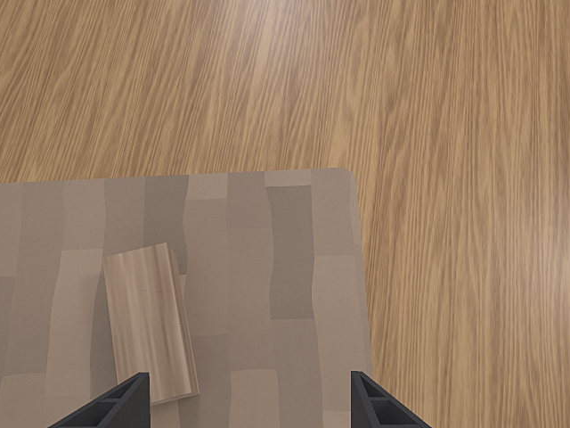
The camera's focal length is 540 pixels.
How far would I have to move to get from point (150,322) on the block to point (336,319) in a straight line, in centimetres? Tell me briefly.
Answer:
Estimated: 11.6 centimetres.
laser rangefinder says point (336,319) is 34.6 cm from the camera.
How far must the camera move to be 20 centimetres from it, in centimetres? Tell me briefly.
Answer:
It works out to 14.6 centimetres.
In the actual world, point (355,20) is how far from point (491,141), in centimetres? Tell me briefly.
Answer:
14.3 centimetres
